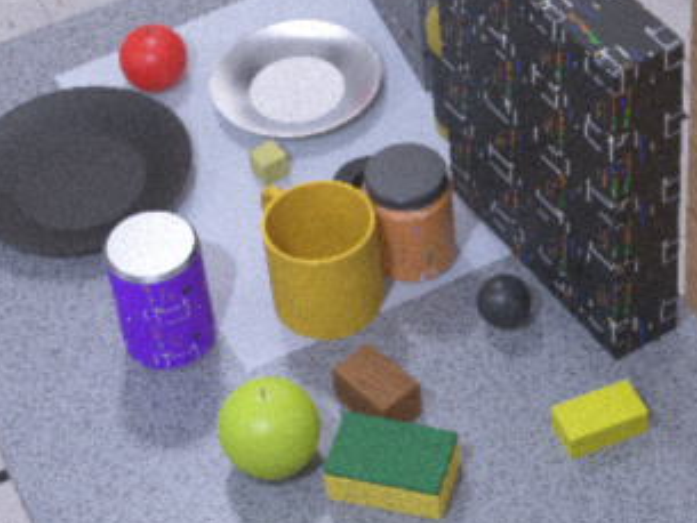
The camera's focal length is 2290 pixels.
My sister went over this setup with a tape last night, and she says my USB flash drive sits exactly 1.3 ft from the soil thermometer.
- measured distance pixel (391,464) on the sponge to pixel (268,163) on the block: 1.1 ft
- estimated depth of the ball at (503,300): 5.8 ft
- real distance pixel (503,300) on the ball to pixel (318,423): 0.6 ft
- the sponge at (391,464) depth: 5.5 ft
